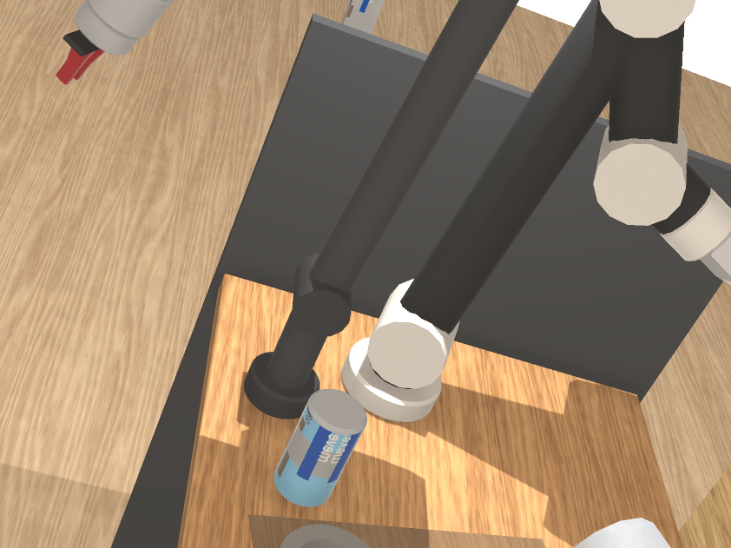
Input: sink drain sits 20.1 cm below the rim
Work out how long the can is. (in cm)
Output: 13.3 cm.
